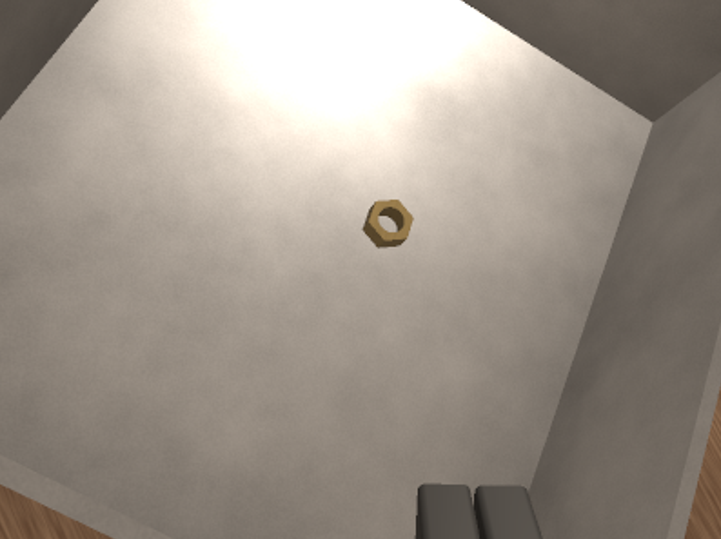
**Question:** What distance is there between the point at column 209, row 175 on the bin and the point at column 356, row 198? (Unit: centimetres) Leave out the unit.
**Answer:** 5.6

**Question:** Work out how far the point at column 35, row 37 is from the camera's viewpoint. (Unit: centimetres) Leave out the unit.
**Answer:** 25

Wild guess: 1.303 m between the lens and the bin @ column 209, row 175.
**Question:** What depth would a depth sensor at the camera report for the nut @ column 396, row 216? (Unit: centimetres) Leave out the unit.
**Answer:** 28.7

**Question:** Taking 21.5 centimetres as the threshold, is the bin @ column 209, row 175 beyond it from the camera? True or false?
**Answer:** true

